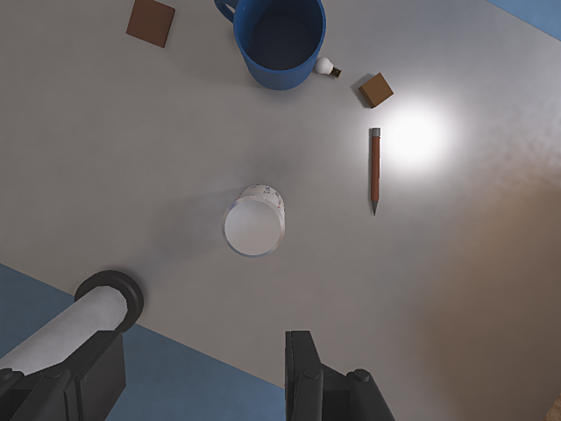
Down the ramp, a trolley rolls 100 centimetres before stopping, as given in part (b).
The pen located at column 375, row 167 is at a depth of 48.2 centimetres.
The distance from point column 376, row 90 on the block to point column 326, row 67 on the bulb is 6.8 centimetres.
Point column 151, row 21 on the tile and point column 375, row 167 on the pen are 33.6 centimetres apart.
